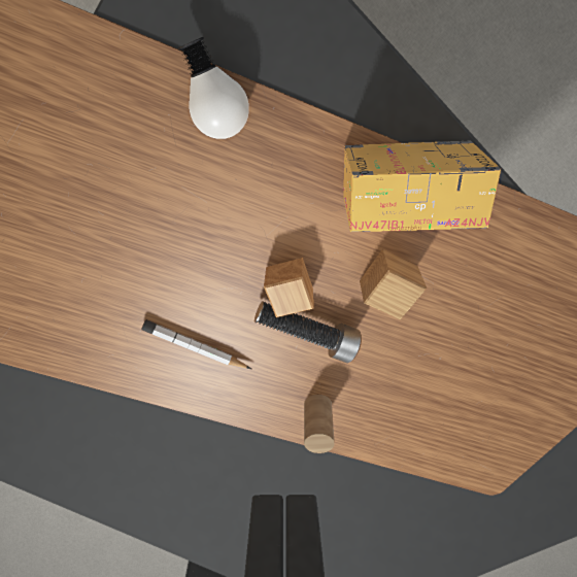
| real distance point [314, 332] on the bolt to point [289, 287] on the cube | 5.5cm |
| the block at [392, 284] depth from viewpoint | 33.6cm |
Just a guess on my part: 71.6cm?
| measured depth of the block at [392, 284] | 33.6cm |
